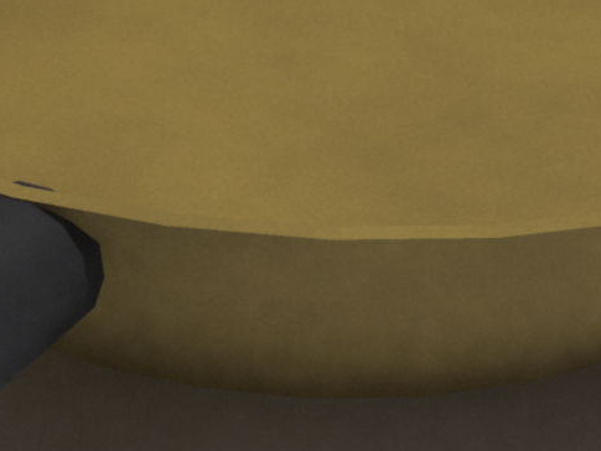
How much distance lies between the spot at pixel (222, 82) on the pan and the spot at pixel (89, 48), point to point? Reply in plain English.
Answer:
Just about 3 cm.
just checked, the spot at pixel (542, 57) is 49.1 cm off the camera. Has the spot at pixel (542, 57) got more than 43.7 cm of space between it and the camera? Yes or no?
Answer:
yes
